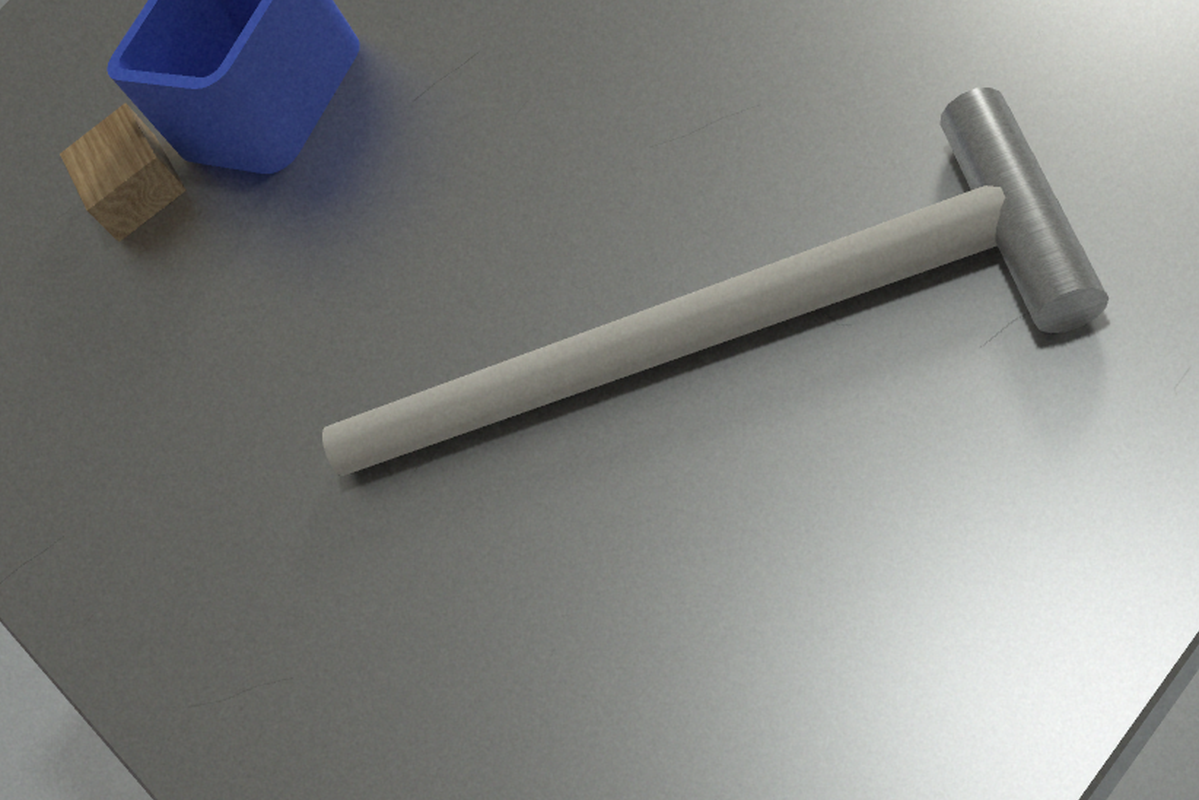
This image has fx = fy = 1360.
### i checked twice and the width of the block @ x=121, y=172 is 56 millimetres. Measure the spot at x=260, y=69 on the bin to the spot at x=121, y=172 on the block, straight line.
110 millimetres

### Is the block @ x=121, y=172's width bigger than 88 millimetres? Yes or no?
No

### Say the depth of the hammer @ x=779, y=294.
561 millimetres

